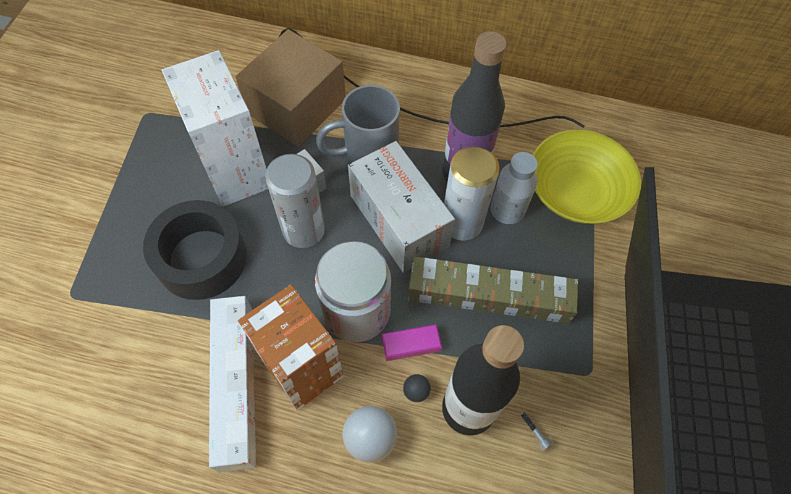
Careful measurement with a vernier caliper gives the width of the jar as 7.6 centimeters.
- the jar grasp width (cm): 7.6
